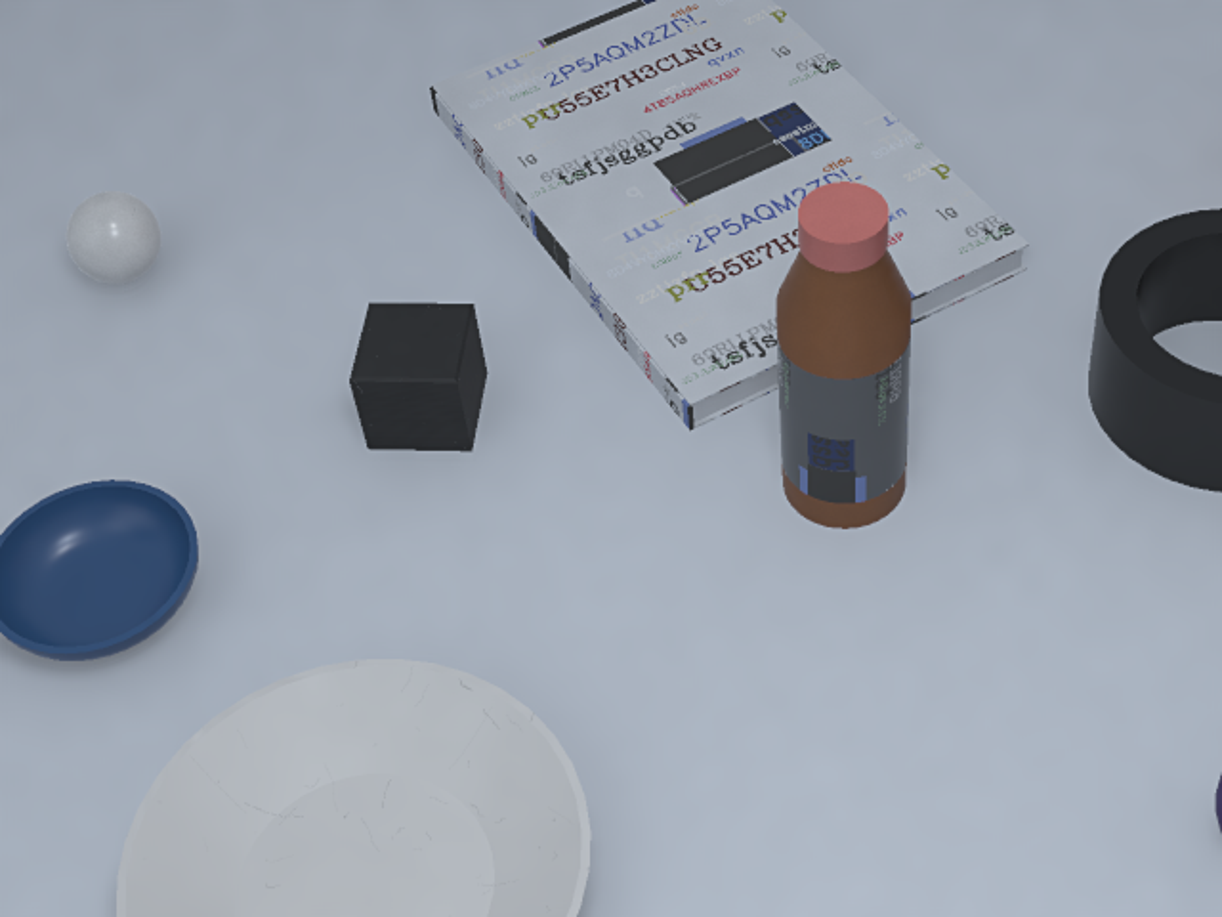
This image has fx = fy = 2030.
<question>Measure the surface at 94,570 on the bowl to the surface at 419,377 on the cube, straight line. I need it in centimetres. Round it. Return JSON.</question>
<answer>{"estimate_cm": 14}</answer>
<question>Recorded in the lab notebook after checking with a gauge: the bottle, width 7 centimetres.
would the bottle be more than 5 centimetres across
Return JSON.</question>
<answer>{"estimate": true}</answer>
